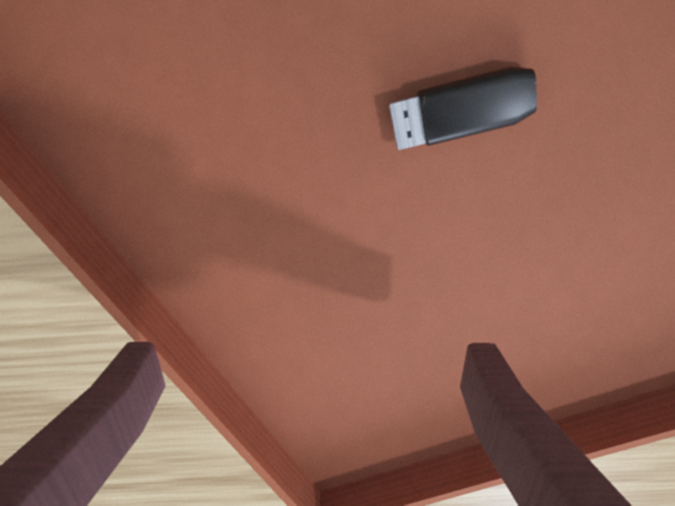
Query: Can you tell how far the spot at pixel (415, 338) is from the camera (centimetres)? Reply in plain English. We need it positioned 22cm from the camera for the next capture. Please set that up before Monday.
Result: I'd estimate 17.4 cm.
